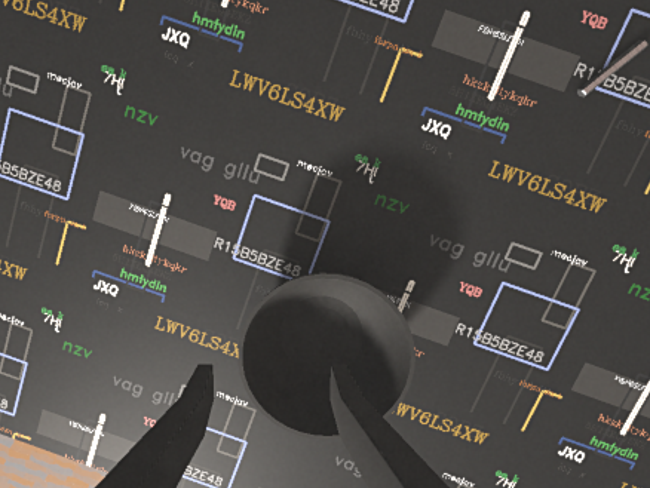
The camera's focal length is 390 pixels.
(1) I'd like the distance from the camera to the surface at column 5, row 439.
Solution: About 1159 millimetres from the camera.
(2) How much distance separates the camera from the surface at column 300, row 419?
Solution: Somewhere near 284 millimetres.
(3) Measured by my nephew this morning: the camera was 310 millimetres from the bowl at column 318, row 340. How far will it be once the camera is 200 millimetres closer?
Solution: That would be 110 millimetres.
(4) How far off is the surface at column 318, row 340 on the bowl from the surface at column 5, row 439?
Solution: Straight line: 1476 millimetres.
